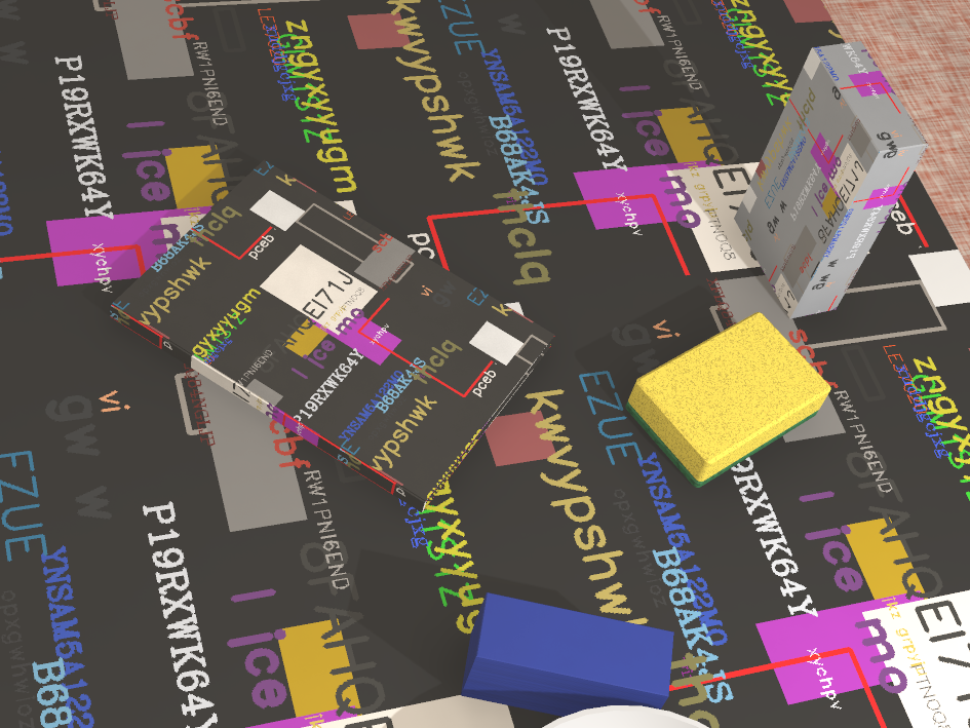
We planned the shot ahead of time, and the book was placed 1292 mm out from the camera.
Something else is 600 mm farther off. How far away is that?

1892 mm.

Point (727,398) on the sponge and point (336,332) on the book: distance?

Approx. 307 mm.

